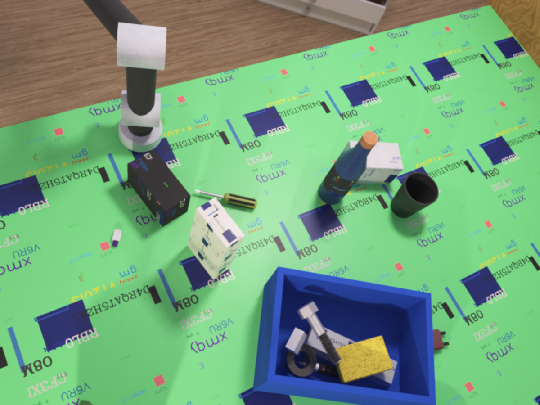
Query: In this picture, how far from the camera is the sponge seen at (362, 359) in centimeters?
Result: About 95.5 cm
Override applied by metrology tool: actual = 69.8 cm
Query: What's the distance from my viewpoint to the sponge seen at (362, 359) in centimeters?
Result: 69.8 cm
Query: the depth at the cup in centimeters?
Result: About 87.3 cm
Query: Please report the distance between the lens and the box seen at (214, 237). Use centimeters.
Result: About 66.4 cm
